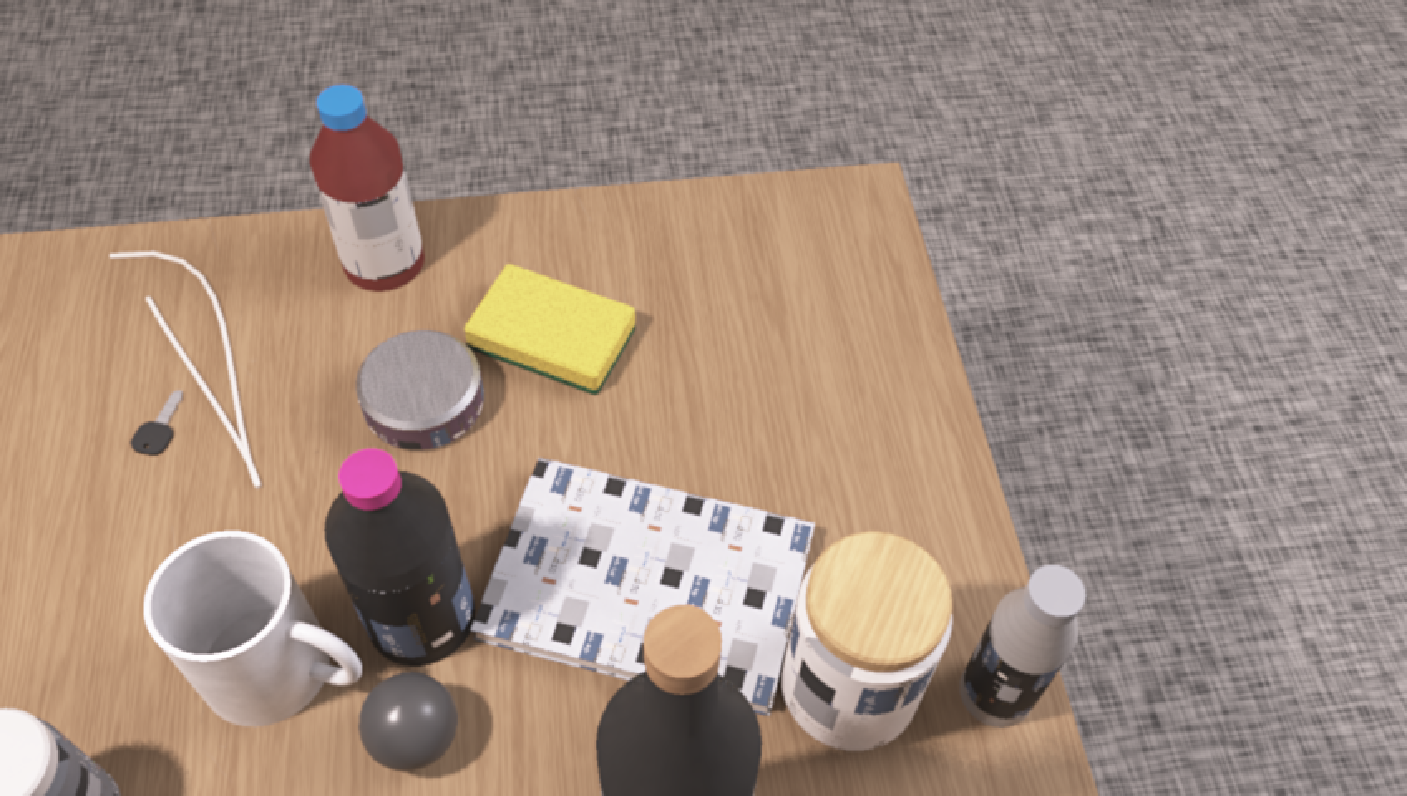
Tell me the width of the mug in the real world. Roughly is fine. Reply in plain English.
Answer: Close to 7 cm.
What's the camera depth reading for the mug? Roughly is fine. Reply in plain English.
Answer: The depth is 78 cm.
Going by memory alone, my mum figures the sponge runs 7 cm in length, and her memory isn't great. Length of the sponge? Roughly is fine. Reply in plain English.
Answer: 11 cm or so.
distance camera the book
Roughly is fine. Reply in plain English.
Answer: Looks like 81 cm.
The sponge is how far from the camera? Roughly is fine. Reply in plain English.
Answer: 91 cm or so.
